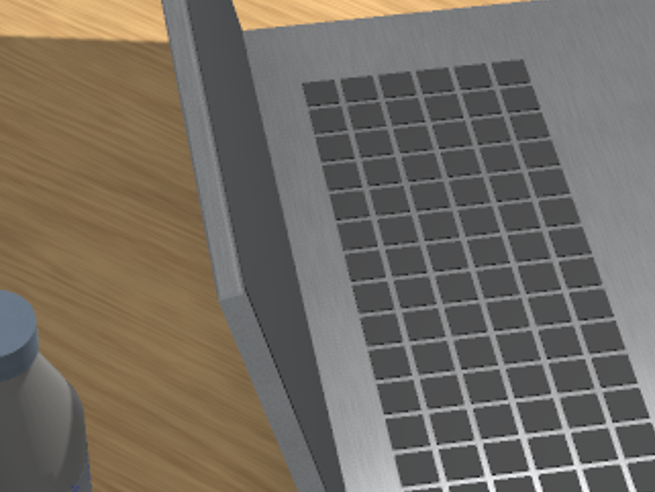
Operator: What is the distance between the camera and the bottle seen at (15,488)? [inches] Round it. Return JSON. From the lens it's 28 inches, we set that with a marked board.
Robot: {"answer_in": 28}
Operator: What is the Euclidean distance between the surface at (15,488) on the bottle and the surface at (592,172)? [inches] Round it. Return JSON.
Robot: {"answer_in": 15}
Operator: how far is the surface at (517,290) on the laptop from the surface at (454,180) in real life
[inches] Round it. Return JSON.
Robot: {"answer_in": 3}
